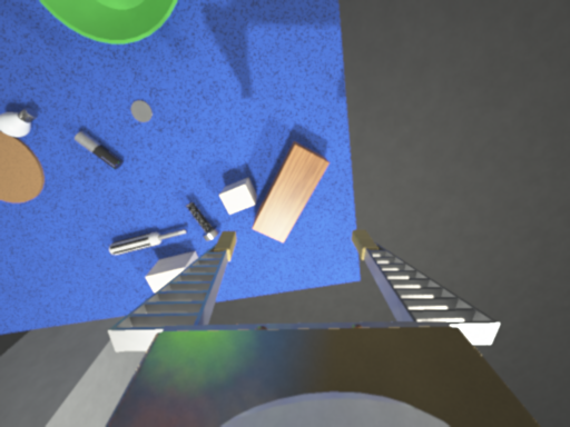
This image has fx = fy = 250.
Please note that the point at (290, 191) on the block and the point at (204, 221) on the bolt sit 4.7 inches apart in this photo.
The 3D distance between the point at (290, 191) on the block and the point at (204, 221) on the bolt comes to 4.7 inches.
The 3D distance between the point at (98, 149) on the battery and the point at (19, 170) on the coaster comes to 4.4 inches.
